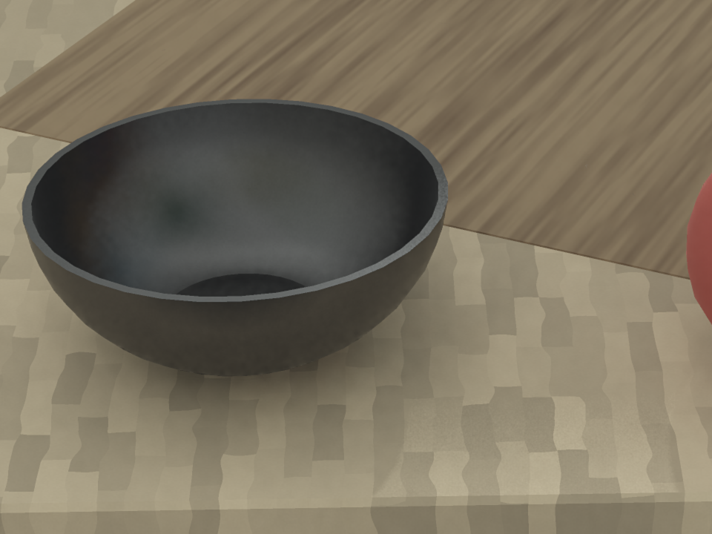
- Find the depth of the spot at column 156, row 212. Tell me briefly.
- It's 84 cm away.
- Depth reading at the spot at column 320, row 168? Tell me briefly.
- Estimated at 84.3 cm.
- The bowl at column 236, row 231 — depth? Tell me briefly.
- Looks like 84.4 cm.
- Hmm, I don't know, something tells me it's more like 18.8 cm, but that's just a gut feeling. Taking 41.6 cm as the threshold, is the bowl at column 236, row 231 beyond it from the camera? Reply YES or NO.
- YES
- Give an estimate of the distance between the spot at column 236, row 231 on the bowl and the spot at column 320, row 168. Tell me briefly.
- I get 3.5 cm.
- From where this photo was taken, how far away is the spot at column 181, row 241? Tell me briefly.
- That's 83.9 cm.
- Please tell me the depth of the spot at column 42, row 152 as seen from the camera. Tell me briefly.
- Its depth is about 92.2 cm.
